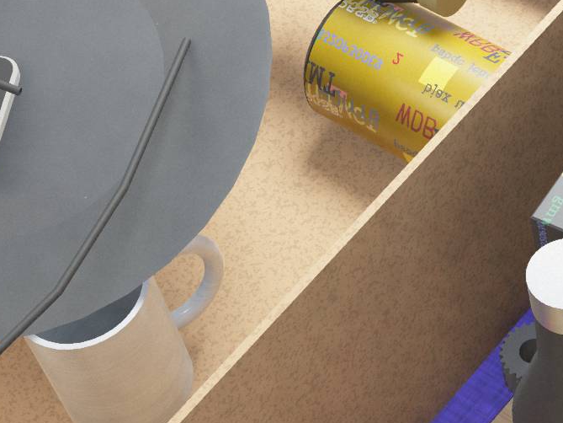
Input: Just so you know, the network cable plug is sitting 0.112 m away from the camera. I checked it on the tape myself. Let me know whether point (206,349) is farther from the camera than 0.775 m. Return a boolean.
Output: true
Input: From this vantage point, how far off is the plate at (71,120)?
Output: roughly 0.93 m
